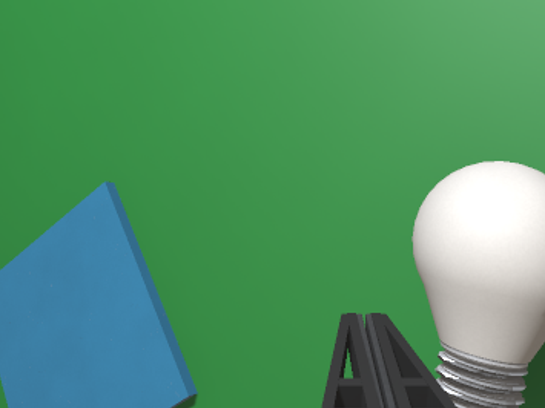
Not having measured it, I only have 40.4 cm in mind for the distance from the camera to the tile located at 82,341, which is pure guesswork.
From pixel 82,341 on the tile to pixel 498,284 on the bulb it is 20.6 cm.
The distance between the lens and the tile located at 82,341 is 30.2 cm.
